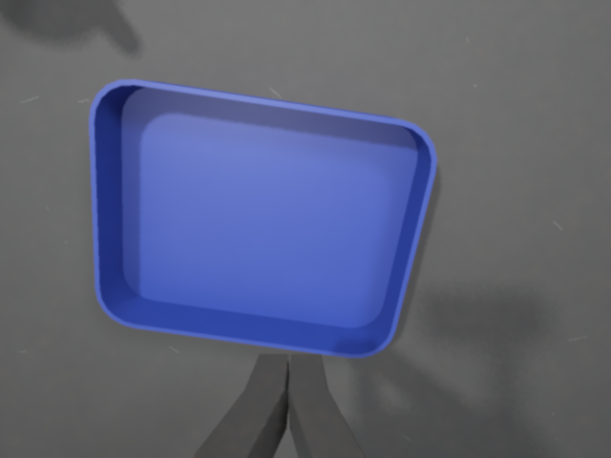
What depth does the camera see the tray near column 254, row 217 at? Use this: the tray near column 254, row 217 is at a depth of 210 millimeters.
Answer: 210 millimeters.
